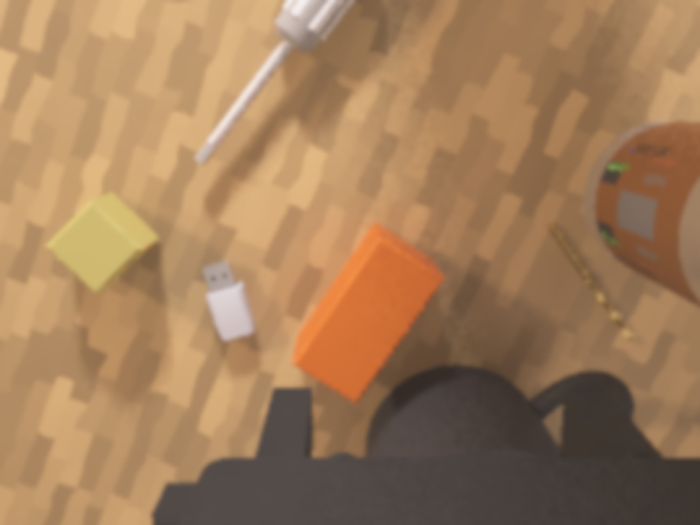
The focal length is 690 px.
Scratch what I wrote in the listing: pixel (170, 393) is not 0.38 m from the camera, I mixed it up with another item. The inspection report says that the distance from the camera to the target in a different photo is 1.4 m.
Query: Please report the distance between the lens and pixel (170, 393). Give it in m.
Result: 0.33
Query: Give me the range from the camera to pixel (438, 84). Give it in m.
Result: 0.3
